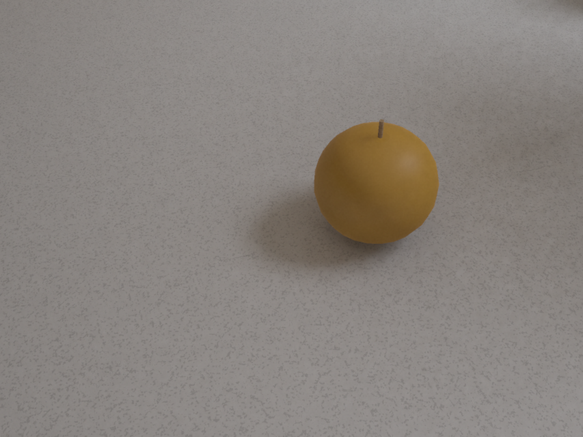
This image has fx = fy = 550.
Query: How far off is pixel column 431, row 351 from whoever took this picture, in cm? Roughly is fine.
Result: 27 cm
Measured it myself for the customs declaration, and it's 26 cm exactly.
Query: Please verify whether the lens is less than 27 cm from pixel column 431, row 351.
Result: Yes
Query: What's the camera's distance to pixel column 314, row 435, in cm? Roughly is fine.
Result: 23 cm
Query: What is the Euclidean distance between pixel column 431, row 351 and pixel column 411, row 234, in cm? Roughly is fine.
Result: 8 cm
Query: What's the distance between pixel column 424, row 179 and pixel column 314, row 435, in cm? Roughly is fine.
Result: 13 cm
